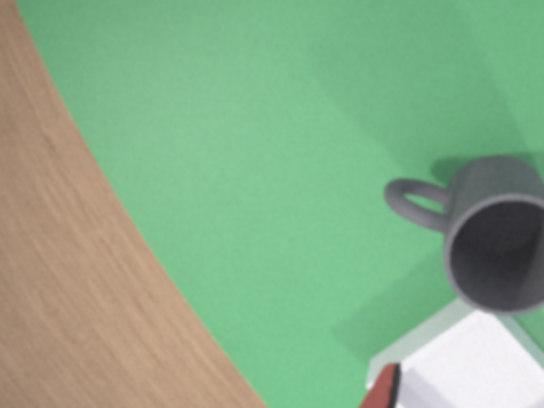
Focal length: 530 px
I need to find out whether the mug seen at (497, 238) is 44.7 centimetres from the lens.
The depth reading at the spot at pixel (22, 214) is 151.6 centimetres.
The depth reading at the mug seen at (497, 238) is 31.2 centimetres.
